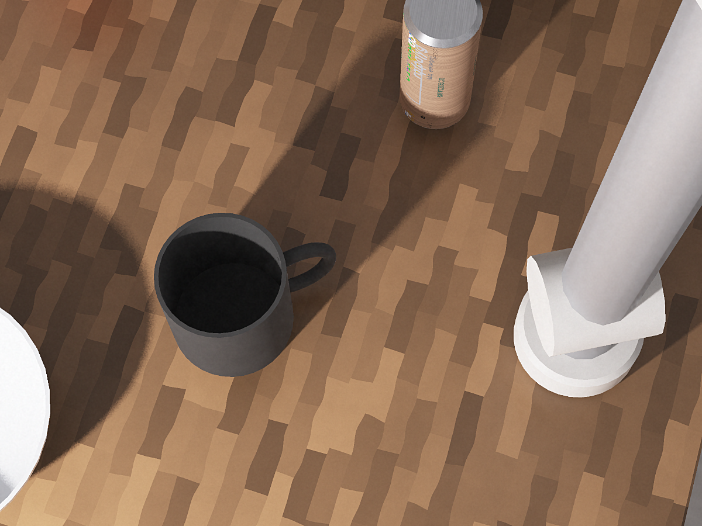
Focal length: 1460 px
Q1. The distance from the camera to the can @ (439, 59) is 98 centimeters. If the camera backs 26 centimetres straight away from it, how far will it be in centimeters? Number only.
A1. 124

